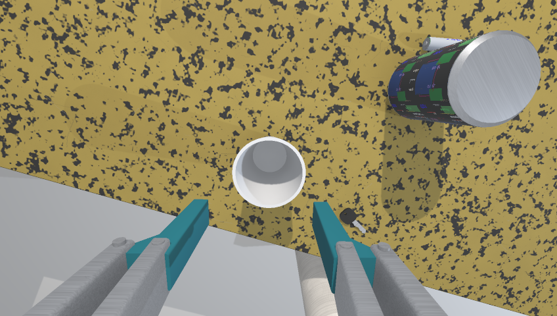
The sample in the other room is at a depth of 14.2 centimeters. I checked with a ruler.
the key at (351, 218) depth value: 32.8 centimeters
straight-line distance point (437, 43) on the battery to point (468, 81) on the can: 11.3 centimeters
